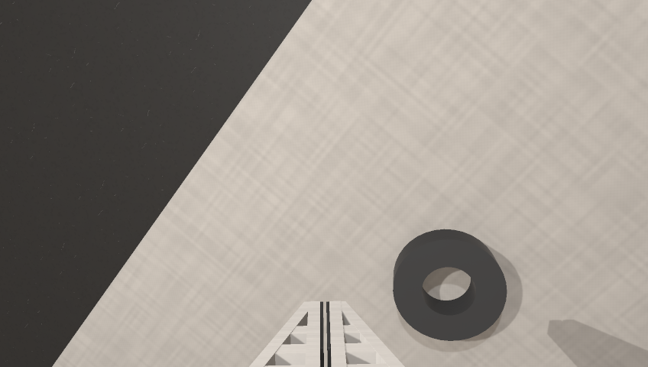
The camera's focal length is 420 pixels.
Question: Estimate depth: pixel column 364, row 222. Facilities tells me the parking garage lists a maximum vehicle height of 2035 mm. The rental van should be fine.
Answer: 275 mm

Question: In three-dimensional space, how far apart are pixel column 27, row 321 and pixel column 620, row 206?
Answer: 1851 mm

